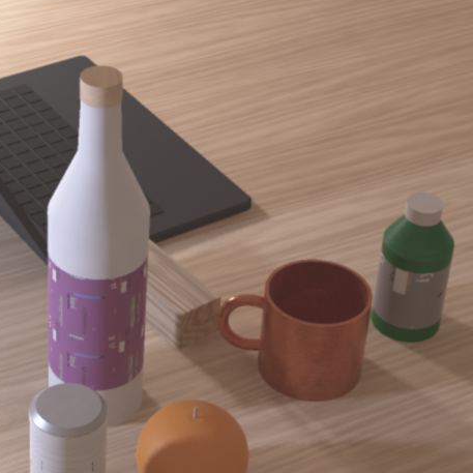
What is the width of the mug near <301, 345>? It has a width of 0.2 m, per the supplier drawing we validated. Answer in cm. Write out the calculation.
Physical size = 20.0 cm (as stated)
So the width is 20.0 cm.
